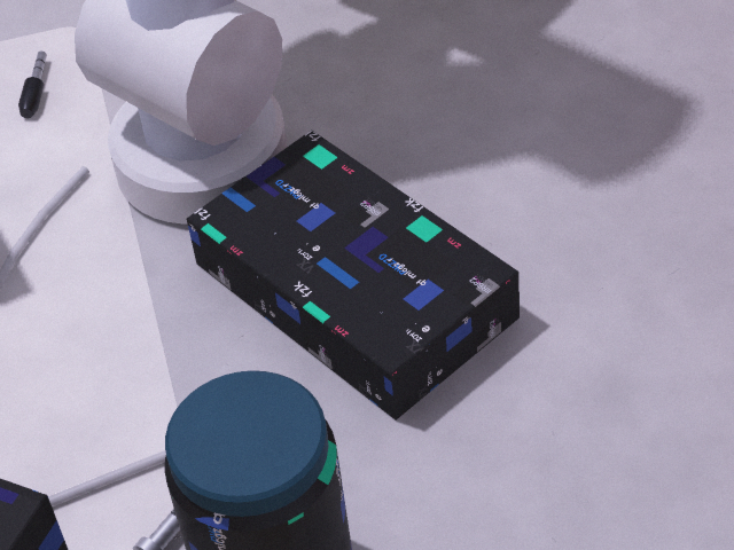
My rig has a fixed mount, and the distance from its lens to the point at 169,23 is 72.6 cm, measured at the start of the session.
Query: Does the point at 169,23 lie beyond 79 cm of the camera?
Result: no
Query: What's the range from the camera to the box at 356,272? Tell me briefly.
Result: That's 72 cm.
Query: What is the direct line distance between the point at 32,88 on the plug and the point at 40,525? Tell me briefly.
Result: Straight line: 29.8 cm.
